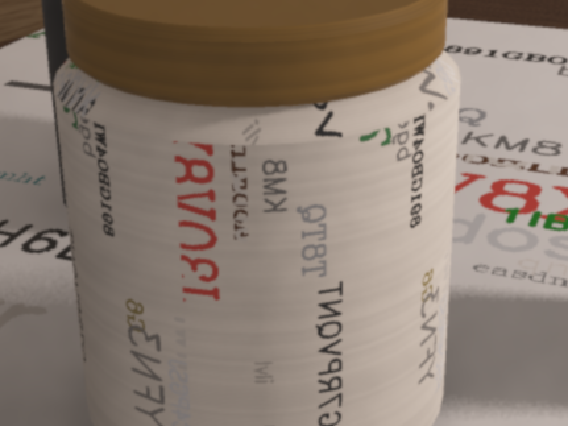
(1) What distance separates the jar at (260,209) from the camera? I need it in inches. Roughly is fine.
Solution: 8 inches
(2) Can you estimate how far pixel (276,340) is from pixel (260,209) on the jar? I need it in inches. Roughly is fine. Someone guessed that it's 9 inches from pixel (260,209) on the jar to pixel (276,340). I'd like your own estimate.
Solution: 1 inch
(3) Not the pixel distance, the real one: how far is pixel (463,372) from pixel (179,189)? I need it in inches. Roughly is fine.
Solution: 4 inches
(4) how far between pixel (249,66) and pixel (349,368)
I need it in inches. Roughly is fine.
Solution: 3 inches
